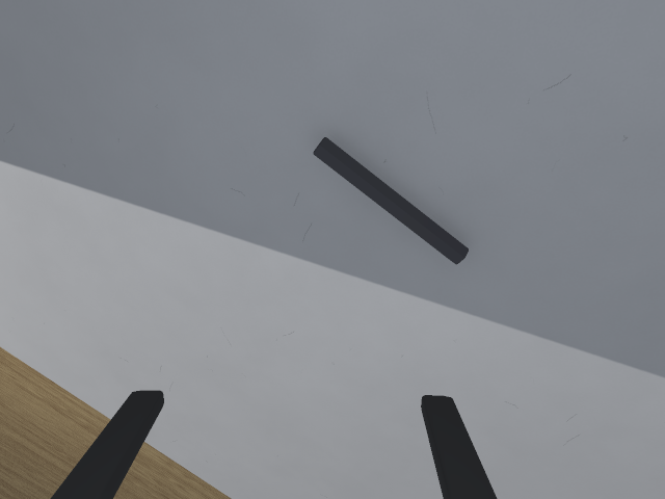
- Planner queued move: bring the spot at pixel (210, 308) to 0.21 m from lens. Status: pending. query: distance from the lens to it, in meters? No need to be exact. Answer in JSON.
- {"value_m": 0.26}
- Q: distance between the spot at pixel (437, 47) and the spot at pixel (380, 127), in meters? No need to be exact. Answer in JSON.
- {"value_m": 0.03}
